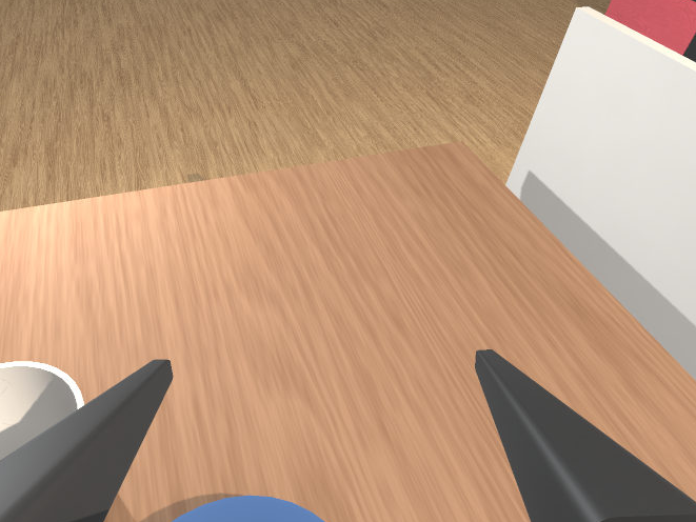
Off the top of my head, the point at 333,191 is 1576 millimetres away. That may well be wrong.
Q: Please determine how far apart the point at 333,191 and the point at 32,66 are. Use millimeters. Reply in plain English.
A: The distance is about 2061 millimetres.
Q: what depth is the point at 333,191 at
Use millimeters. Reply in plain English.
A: It's roughly 524 millimetres from the lens.
